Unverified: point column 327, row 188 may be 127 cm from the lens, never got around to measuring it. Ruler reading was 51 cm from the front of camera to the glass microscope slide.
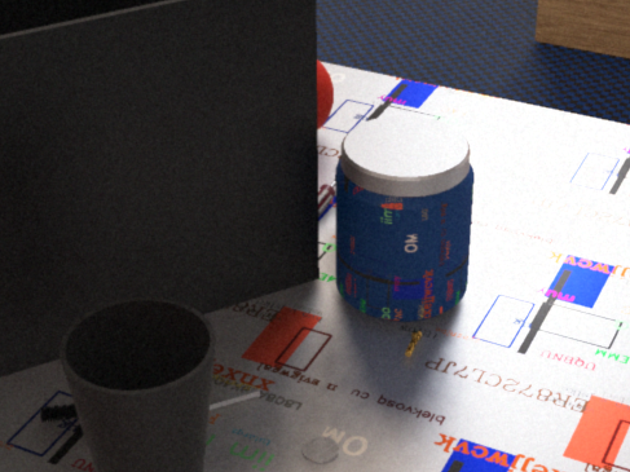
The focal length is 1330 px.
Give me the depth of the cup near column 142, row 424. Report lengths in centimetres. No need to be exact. 67
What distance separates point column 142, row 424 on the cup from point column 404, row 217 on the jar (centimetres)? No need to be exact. 22
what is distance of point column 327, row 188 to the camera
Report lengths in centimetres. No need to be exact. 97
